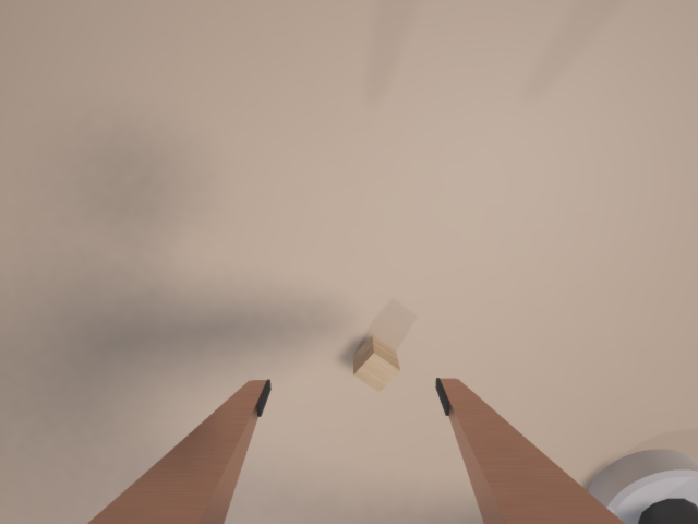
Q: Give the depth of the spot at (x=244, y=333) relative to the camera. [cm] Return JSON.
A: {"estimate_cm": 21.6}
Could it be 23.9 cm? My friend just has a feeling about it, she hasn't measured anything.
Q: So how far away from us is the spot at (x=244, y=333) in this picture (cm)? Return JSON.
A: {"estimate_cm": 21.6}
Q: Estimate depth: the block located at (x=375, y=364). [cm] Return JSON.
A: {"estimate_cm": 19.6}
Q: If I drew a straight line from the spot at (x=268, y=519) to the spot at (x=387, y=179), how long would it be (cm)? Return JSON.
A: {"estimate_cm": 30}
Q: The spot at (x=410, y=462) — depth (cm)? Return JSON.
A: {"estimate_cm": 24.9}
